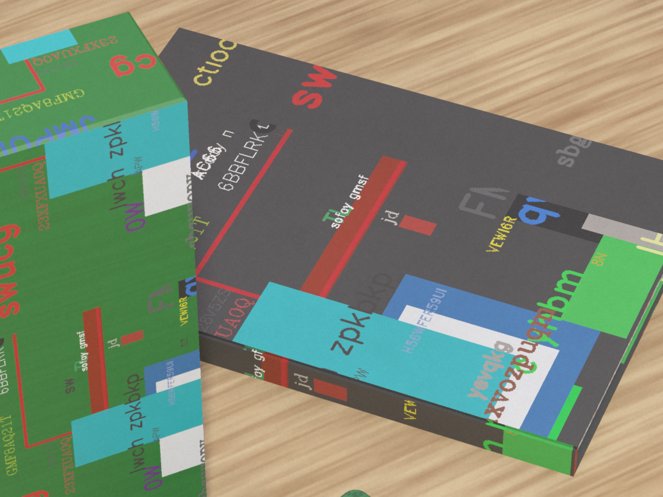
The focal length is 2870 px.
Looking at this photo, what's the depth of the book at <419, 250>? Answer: It's roughly 84cm from the lens.
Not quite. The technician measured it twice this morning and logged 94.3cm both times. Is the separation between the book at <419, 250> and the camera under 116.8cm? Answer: yes
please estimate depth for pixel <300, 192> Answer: Depth: 96.3cm.
